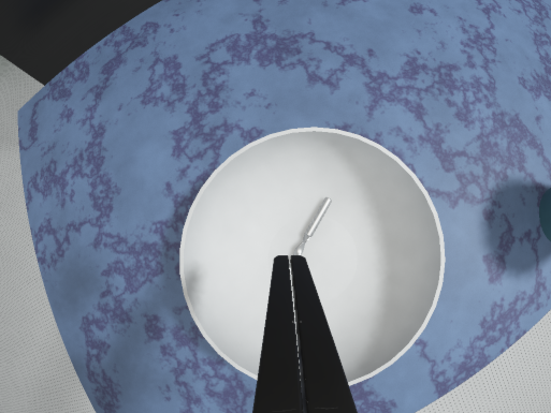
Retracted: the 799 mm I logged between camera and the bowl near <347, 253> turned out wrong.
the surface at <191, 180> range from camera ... 276 mm
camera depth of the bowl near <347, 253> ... 243 mm
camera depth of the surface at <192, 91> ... 294 mm
